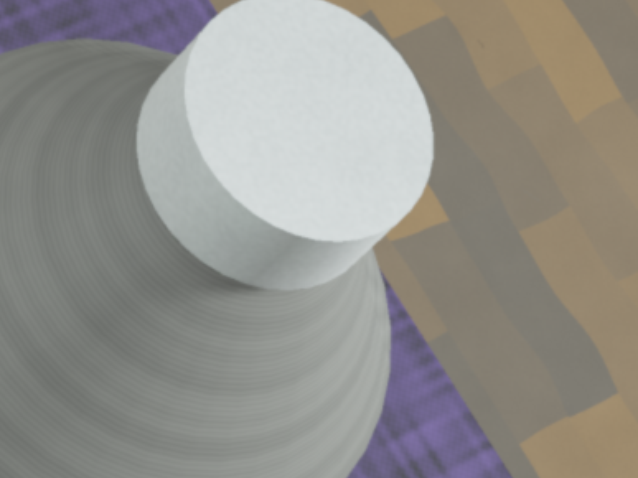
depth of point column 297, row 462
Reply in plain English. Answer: The depth is 0.592 meters.
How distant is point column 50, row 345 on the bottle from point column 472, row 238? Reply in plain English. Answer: I get 0.972 meters.
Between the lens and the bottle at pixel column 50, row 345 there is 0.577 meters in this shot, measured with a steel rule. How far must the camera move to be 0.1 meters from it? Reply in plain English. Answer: It works out to 0.477 meters.
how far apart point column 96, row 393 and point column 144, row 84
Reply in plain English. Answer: I get 0.035 meters.
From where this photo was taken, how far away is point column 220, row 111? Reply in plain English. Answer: The camera is 0.56 meters from point column 220, row 111.
